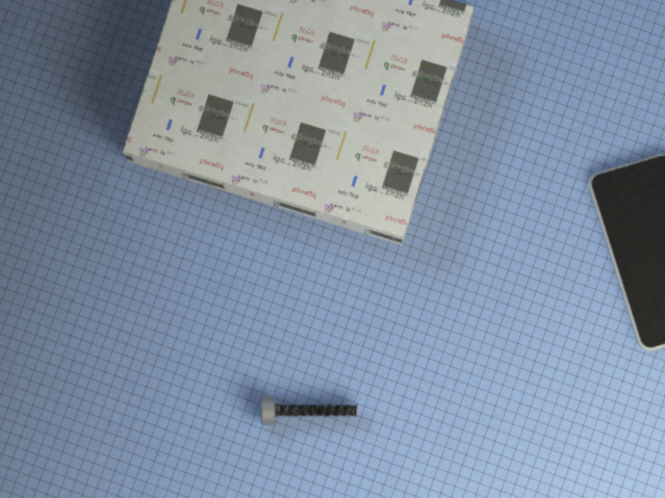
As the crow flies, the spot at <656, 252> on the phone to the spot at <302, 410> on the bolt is 0.3 m.
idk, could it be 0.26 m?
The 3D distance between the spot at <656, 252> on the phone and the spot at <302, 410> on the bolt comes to 0.3 m.
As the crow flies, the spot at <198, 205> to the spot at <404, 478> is 0.27 m.
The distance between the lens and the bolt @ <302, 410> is 1.94 m.
